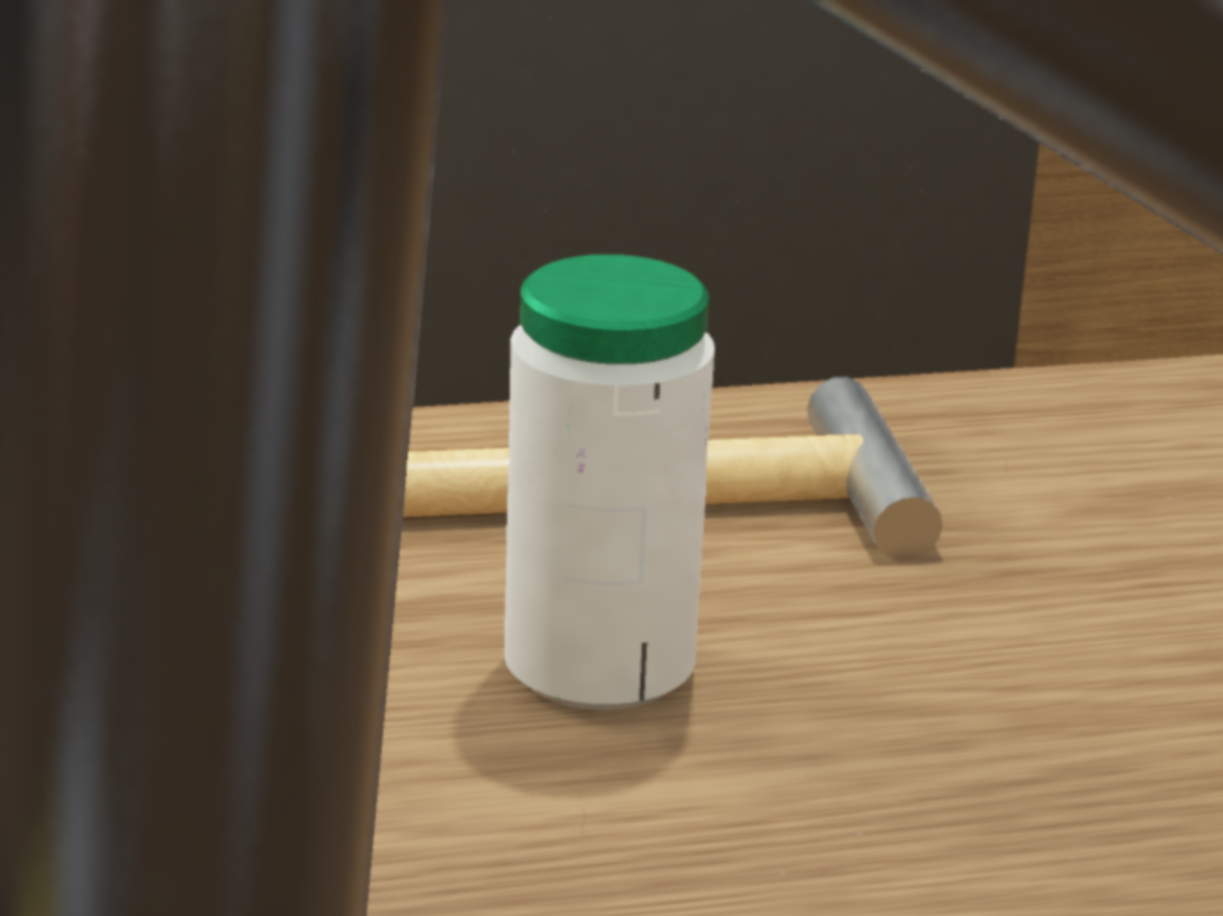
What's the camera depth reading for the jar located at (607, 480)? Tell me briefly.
Estimated at 94 centimeters.

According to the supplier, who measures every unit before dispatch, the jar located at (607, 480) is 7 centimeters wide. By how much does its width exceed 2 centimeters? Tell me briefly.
Going by the figure you gave, it's 5 centimeters.

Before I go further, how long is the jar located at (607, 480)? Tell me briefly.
16 centimeters end to end.

